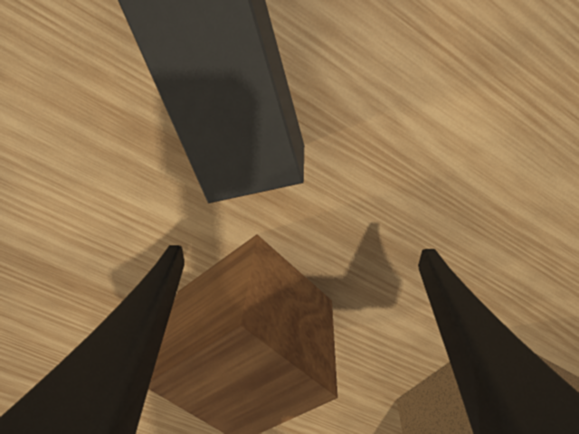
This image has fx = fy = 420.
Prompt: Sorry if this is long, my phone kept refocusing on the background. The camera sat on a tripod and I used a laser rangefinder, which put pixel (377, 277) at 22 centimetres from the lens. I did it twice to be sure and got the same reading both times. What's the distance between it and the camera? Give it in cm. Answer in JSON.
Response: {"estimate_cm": 22}

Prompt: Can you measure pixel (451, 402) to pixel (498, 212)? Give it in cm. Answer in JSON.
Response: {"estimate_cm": 11.8}

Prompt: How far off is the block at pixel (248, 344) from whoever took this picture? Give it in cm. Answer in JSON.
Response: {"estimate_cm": 16.4}

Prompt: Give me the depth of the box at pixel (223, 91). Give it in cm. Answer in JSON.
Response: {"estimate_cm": 13.3}

